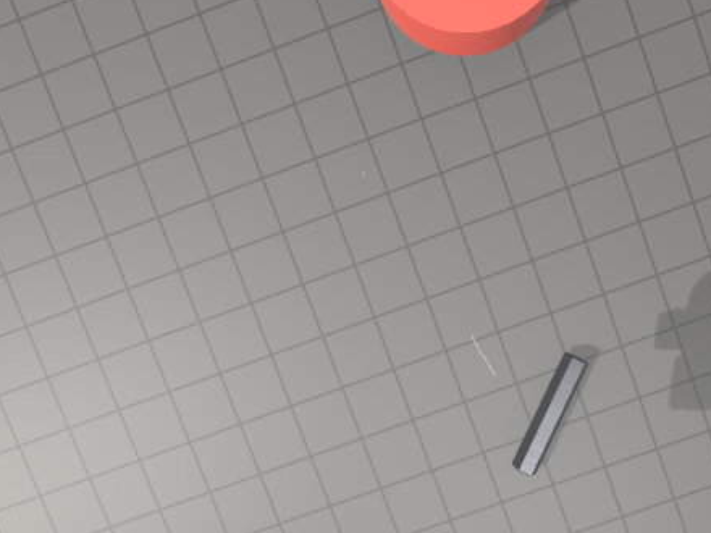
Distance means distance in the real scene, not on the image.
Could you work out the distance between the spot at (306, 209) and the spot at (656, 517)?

14.7 centimeters

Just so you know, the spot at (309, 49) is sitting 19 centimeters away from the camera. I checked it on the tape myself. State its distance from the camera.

19 centimeters

